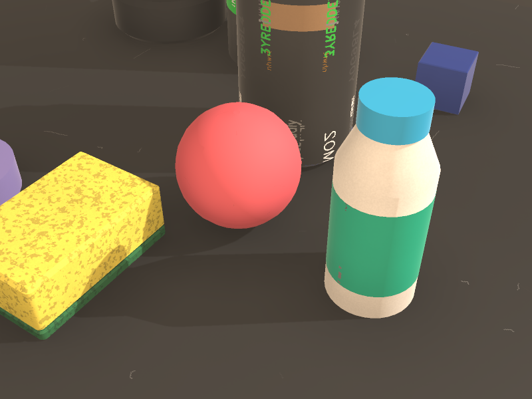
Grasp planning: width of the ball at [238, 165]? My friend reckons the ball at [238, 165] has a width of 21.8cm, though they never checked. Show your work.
Distance from the camera ≈ 33.5 cm
Endpoints: (194, 121), (282, 210)
Size in pixels = √((282 − 194)² + (210 − 121)²) = 125 px
Focal length ≈ 660 px
Physical size = distance from the camera × size in pixels ÷ focal length = 33.5 × 125 ÷ 660 = 6.3 cm
